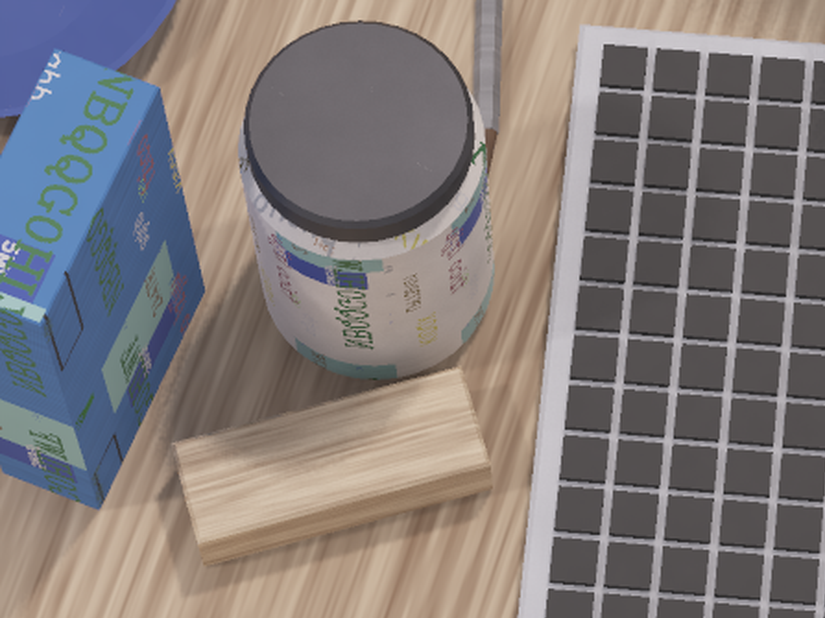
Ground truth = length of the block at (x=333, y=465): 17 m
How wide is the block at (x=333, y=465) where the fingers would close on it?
0.04 m
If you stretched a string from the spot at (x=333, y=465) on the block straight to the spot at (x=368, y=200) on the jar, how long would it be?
0.12 m
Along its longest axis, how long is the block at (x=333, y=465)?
17 m can't be right. It looks like about 0.1 m.
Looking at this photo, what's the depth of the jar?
1.46 m
